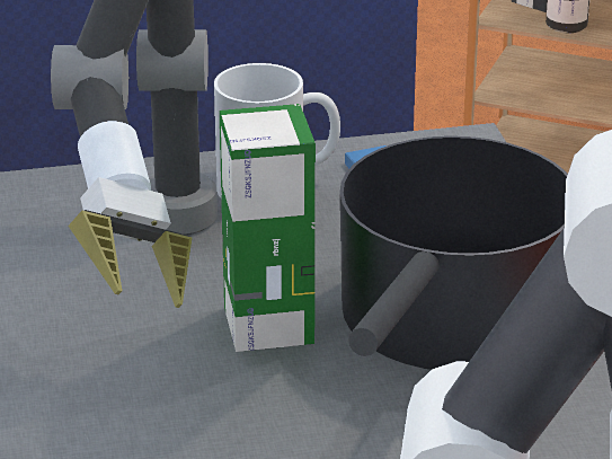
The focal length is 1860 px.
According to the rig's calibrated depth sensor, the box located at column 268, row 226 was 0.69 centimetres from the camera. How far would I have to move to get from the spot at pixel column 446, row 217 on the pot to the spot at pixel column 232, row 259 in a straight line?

25 centimetres

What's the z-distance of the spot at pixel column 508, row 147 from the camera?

162.6 centimetres

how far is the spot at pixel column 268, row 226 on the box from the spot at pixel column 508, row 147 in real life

25.4 centimetres

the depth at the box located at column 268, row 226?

I think there's been a mix-up: it looks like 149.6 centimetres, not 0.69 centimetres.

